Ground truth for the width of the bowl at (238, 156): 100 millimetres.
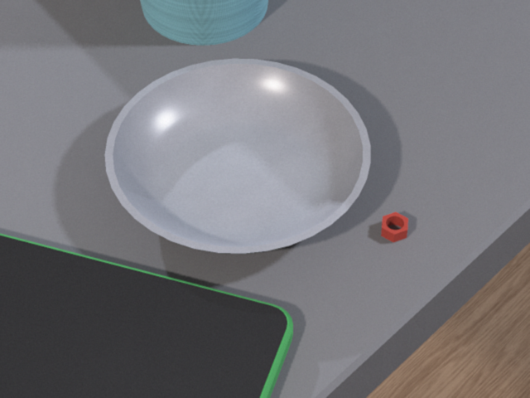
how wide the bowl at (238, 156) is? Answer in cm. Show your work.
Real span = 10.0 cm, as given
There's nothing to calculate: the width is 10.0 cm.
